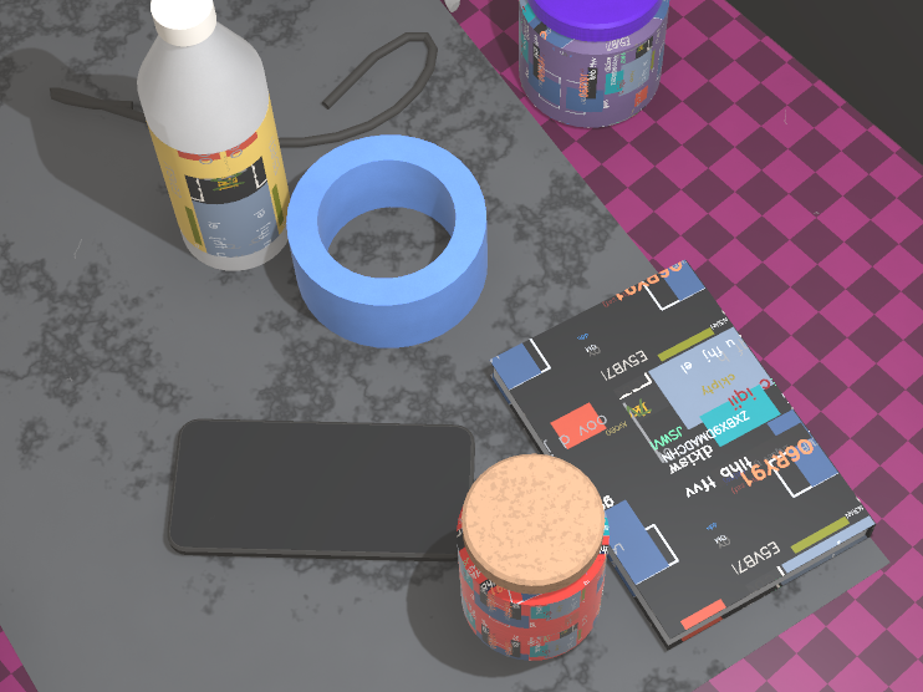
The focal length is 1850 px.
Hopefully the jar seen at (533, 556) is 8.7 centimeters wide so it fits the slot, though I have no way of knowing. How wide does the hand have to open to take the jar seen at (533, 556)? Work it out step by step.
Depth ~ 88.0 cm
Endpoints: (458, 557), (606, 557)
Size in pixels = 606 - 458 = 148 px
Real size = depth * size in pixels / focal length = 88.0 * 148 / 1850 = 7.0 cm
